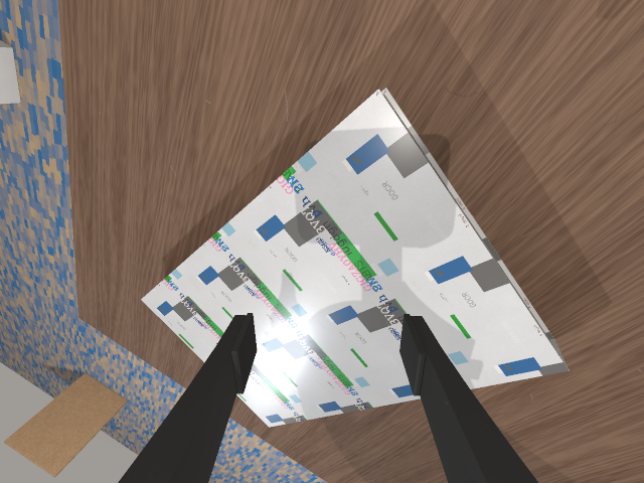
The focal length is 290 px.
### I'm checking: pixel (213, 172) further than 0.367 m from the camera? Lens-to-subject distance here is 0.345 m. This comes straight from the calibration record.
no

